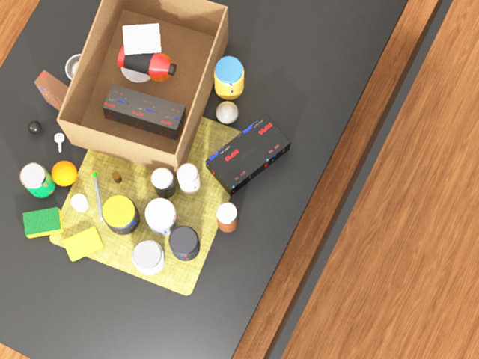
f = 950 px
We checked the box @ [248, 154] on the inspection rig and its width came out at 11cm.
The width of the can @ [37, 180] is 6cm.
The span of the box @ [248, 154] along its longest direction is 21cm.
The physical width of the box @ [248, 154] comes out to 11cm.
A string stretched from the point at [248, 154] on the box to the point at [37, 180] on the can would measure 53cm.
